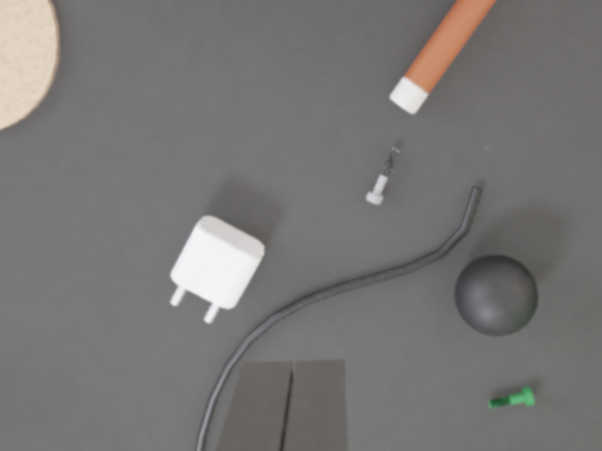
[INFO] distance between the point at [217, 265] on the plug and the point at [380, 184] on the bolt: 9 cm
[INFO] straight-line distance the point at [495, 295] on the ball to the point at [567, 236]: 6 cm
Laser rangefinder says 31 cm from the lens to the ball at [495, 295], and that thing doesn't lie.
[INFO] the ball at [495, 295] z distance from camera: 31 cm
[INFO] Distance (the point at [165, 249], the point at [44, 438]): 14 cm
